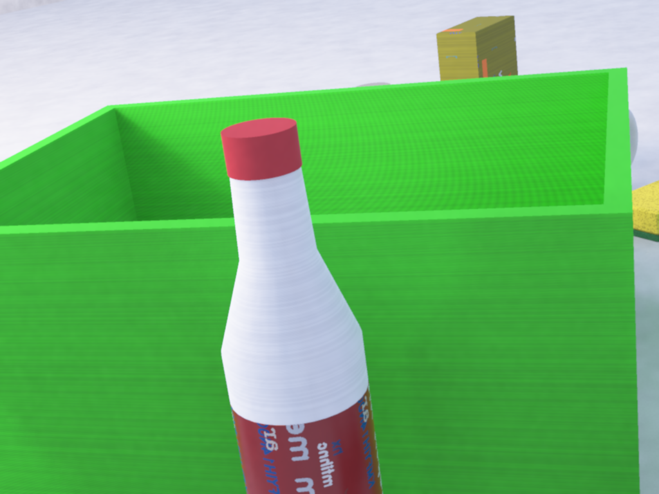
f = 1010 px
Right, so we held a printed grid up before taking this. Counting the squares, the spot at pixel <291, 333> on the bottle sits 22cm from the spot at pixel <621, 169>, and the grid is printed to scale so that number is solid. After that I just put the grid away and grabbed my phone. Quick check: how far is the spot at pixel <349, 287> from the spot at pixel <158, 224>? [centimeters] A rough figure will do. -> 12cm
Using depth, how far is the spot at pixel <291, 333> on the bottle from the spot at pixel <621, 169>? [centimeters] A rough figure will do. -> 22cm
